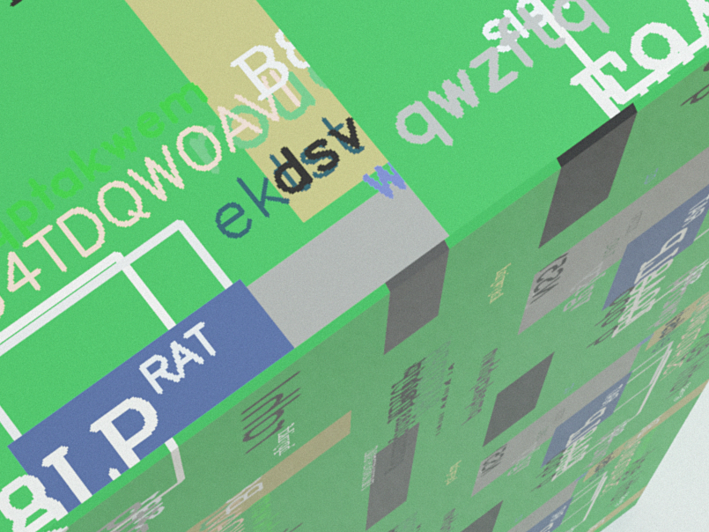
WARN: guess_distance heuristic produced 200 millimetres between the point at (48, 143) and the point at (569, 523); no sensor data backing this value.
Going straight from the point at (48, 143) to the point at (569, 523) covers 258 millimetres.
